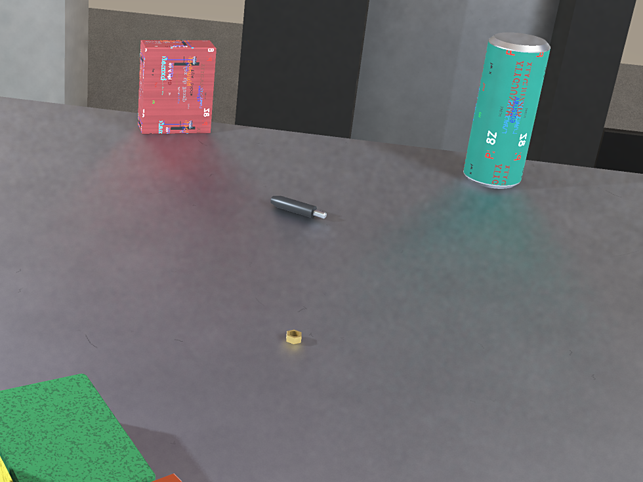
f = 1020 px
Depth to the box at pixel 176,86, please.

998 millimeters

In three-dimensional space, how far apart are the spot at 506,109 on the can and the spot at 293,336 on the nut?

363 millimeters

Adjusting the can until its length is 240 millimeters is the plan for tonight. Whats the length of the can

139 millimeters

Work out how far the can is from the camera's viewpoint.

899 millimeters

